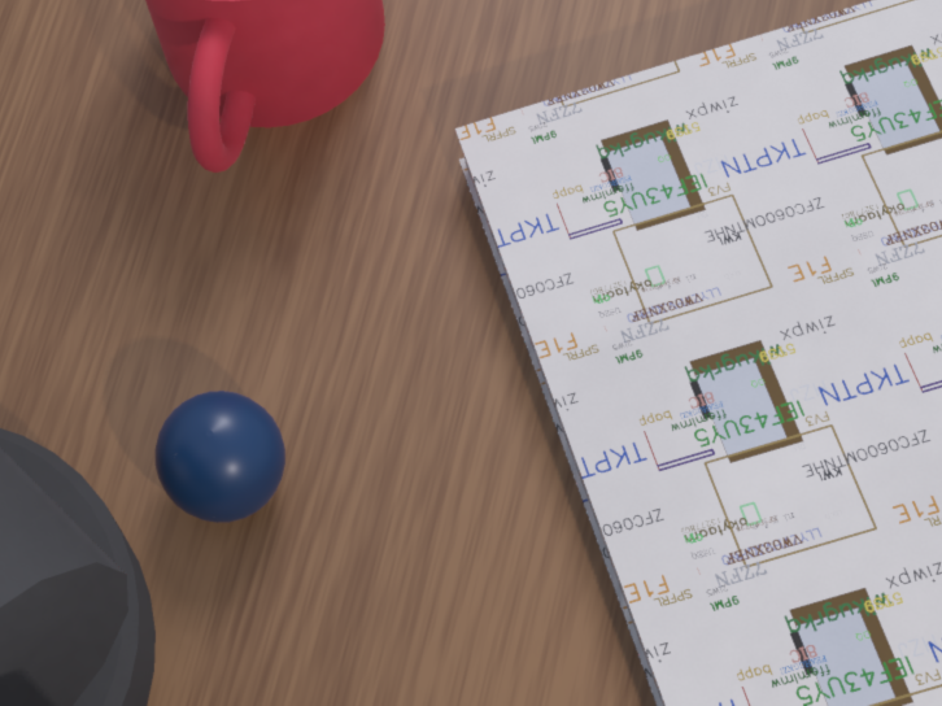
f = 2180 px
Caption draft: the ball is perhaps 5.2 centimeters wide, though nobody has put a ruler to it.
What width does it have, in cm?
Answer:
3.9
